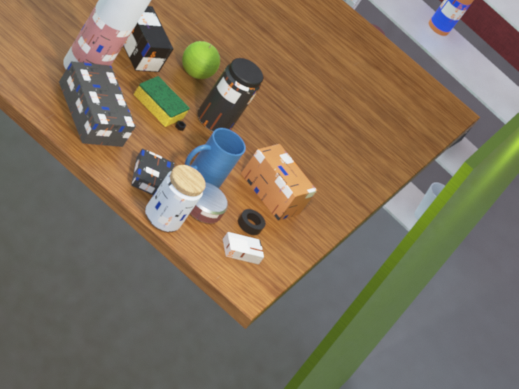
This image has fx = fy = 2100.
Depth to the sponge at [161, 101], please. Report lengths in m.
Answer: 4.27 meters
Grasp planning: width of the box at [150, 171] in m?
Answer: 0.06 meters
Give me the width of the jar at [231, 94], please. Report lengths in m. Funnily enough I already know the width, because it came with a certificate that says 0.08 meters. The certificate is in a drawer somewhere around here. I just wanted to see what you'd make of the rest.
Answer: 0.08 meters
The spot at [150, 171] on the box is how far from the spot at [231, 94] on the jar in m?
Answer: 0.28 meters
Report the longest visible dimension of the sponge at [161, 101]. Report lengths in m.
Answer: 0.11 meters
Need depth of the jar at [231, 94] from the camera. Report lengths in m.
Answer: 4.35 meters
